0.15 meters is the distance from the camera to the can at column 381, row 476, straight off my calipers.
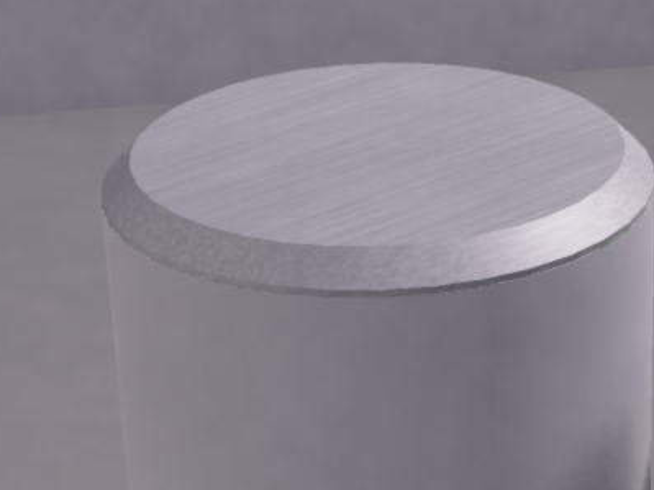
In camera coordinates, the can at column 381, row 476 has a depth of 0.15 meters.
